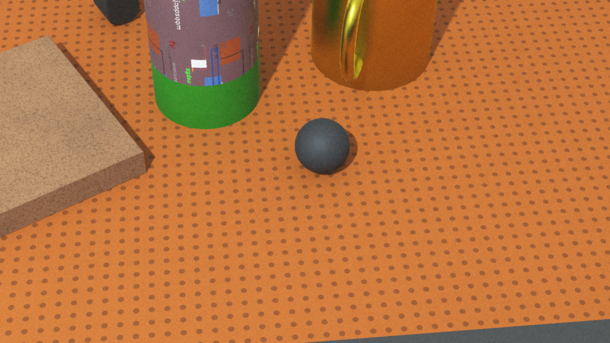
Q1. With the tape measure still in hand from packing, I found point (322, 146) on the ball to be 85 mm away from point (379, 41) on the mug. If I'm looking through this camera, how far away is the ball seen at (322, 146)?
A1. ~574 mm

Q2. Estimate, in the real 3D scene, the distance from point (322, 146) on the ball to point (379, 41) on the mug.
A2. 85 mm

